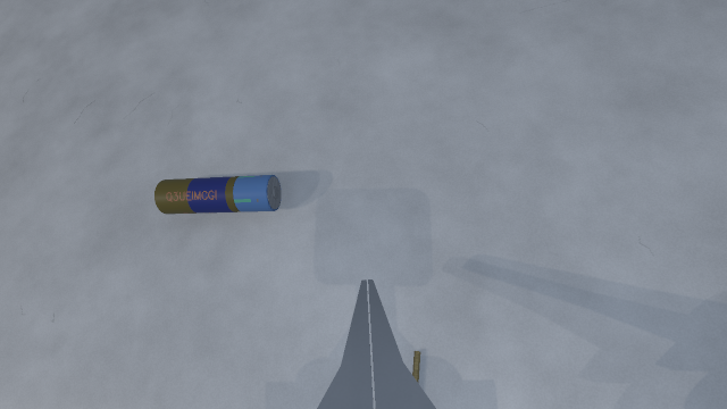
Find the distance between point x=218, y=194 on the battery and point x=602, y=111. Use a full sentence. Between point x=218, y=194 on the battery and point x=602, y=111, the distance is 8.7 in.
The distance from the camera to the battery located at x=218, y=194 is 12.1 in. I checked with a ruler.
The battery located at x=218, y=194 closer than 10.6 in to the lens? no
